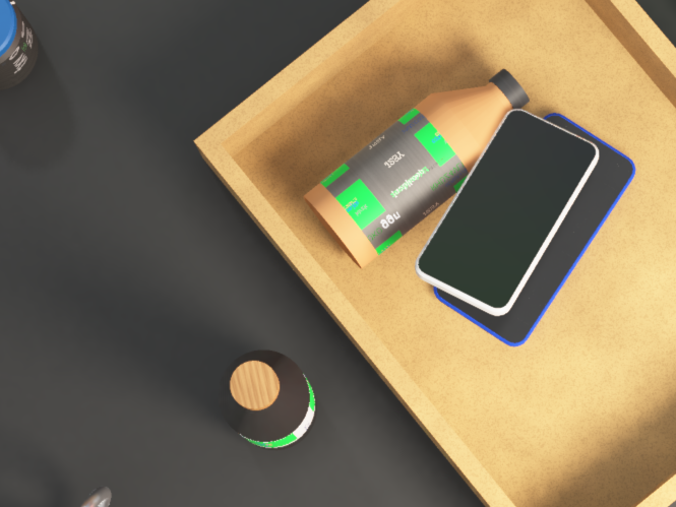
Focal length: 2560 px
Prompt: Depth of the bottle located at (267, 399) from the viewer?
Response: The range from the camera to the bottle located at (267, 399) is 5.2 feet.

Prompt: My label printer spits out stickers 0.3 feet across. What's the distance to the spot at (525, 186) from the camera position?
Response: The z-distance from the camera to the spot at (525, 186) is 5.8 feet.

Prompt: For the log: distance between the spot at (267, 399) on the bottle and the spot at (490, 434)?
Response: Measured point to point, the spot at (267, 399) on the bottle and the spot at (490, 434) are 0.9 feet apart.

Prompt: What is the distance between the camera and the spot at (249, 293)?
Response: The camera sees the spot at (249, 293) at a depth of 6 feet.

